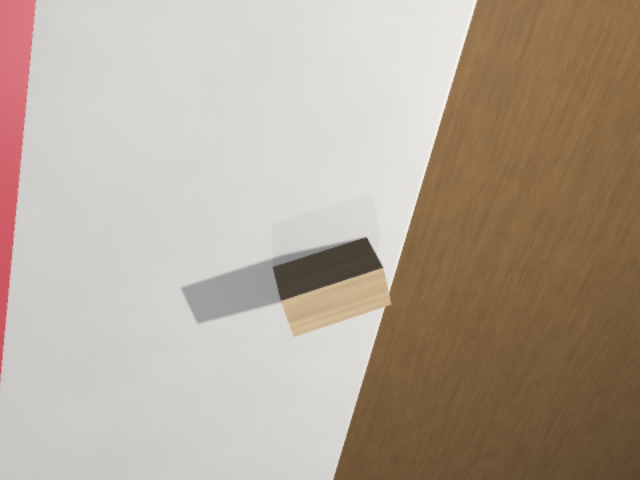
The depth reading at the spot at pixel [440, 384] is 1564 millimetres.
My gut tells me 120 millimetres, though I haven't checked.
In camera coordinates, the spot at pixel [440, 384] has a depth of 1564 millimetres.
